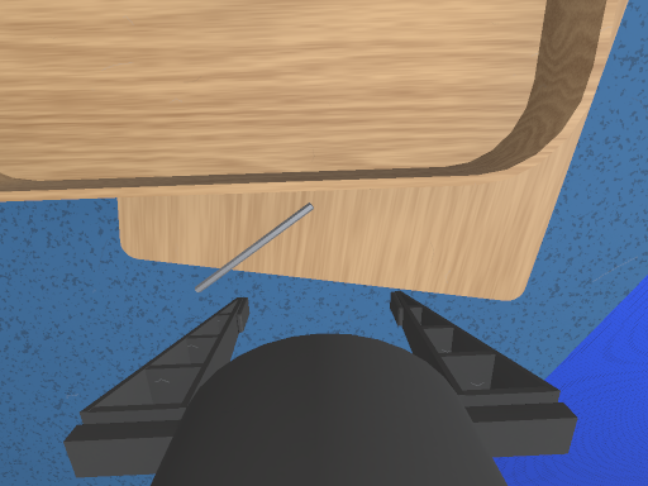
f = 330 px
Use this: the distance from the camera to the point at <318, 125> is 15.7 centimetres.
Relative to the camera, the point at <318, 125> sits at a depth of 15.7 centimetres.
